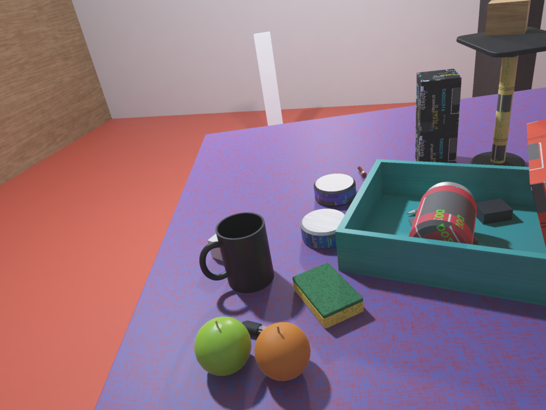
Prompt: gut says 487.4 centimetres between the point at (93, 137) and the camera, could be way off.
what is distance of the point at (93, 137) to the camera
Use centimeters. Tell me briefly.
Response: Depth: 449.5 centimetres.

